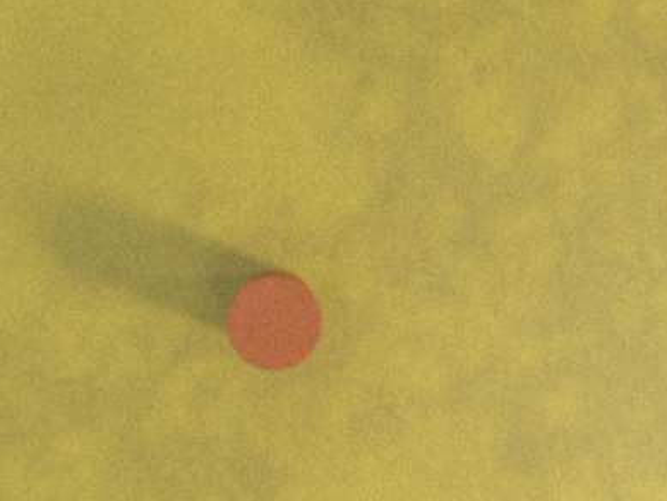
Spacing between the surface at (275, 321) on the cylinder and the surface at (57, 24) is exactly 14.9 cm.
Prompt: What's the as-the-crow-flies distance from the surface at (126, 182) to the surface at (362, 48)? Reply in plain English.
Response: The vector from the surface at (126, 182) to the surface at (362, 48) has a length of 10.9 cm.

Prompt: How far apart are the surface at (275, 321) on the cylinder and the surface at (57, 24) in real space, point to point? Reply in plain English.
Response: Going straight from the surface at (275, 321) on the cylinder to the surface at (57, 24) covers 14.9 cm.

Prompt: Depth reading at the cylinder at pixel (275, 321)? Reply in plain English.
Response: The distance between the lens and the cylinder at pixel (275, 321) is 20.3 cm.

